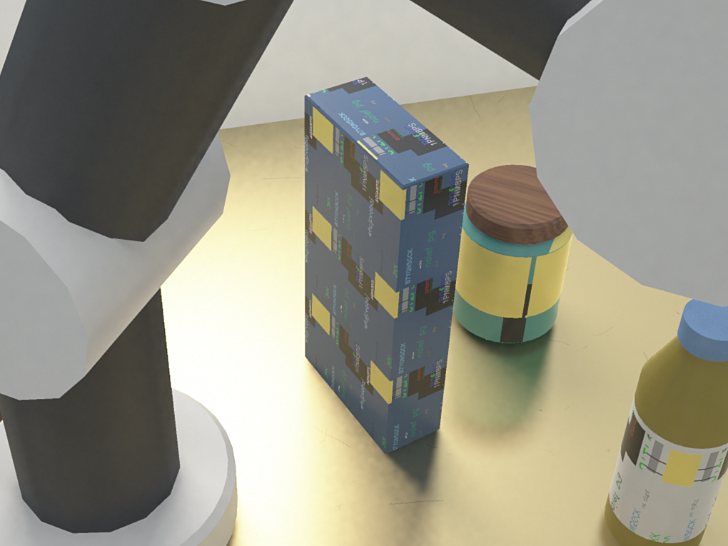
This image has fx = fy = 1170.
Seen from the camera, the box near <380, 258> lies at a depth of 22.7 inches.
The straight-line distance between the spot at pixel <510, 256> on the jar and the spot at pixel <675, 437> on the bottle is 6.5 inches.
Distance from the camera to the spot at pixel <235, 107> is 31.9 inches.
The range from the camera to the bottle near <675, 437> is 19.7 inches.
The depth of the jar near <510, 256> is 24.2 inches.
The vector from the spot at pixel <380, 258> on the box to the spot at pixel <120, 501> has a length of 6.2 inches.
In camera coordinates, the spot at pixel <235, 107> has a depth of 31.9 inches.
